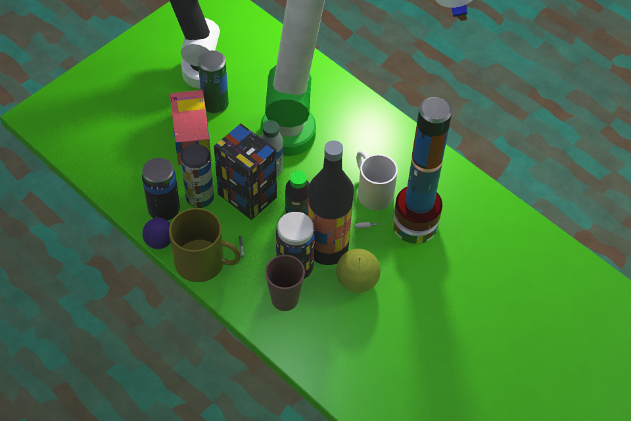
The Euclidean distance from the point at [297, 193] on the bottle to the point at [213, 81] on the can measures 29 centimeters.
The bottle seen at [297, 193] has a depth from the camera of 200 centimeters.
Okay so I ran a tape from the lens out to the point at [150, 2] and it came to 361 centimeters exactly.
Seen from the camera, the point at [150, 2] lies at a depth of 361 centimeters.
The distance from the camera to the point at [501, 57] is 351 centimeters.
